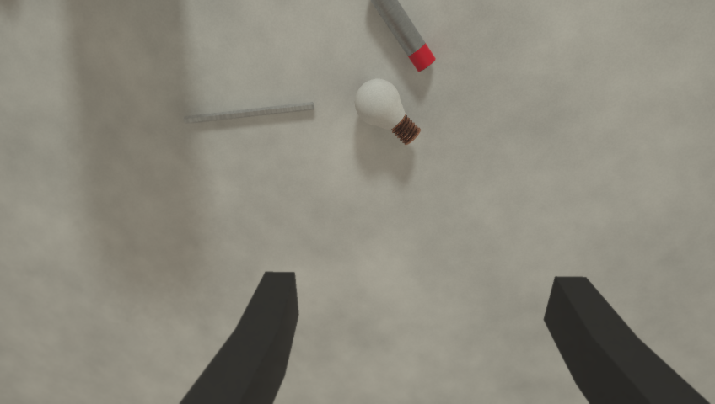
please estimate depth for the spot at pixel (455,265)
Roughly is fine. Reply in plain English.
27 centimeters or so.

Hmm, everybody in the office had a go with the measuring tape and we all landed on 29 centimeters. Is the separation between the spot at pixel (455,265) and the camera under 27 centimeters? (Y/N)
N

